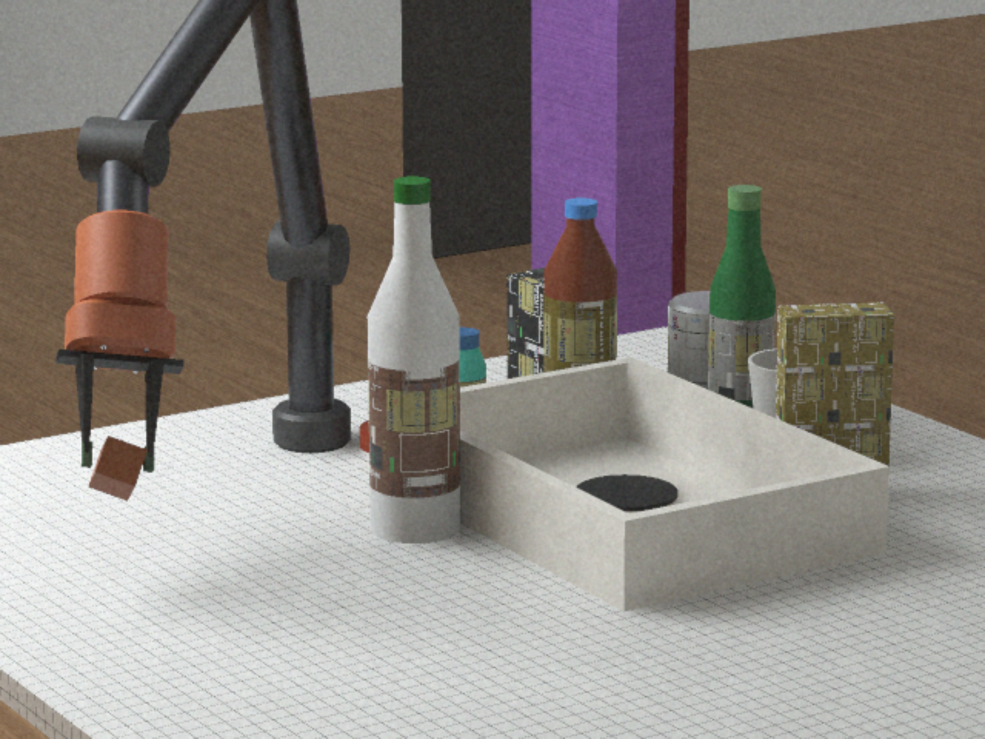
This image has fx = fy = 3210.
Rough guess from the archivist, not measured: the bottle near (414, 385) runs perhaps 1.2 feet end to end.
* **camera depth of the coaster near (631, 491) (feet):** 9.1
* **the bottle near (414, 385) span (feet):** 1
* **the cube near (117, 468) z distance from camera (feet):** 8.3
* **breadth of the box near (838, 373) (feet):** 0.3
